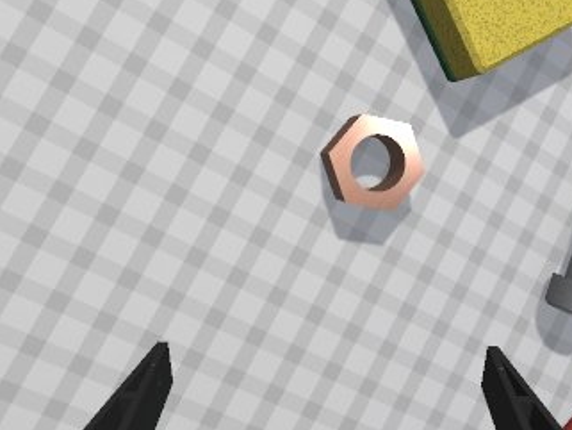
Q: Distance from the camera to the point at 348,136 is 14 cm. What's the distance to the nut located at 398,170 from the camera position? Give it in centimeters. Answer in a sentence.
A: That's 15 cm.
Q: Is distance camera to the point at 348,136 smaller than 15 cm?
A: Yes.
